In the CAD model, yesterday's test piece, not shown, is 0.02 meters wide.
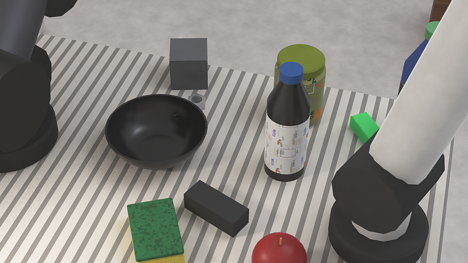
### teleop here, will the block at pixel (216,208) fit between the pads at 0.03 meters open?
No.

